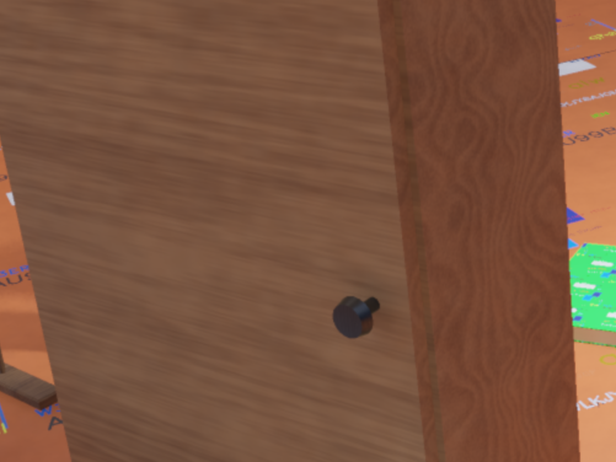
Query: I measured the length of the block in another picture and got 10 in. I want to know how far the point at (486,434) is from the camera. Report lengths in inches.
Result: 40.9 in
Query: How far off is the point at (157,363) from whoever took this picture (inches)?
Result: 45.2 in
